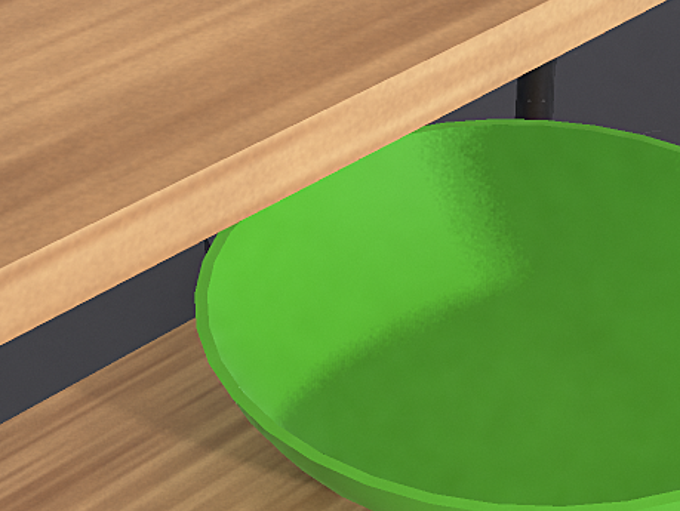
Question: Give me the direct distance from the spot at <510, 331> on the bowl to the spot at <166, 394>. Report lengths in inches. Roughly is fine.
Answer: 4

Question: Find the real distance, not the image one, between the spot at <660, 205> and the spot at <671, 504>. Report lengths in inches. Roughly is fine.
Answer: 5

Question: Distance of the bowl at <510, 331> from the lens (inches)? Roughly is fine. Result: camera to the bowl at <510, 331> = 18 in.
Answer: 18

